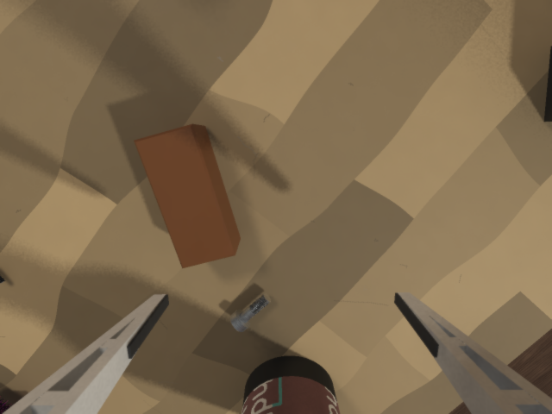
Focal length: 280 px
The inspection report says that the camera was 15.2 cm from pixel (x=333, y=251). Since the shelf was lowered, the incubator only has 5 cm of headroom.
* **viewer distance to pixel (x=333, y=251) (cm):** 15.2
